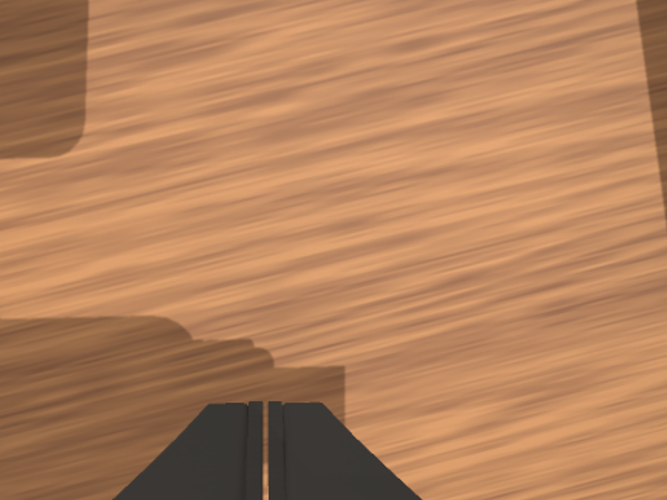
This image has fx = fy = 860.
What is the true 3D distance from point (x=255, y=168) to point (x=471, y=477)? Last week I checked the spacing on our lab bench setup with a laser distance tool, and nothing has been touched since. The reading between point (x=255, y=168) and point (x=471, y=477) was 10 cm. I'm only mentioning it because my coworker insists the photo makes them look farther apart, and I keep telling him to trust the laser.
10 cm

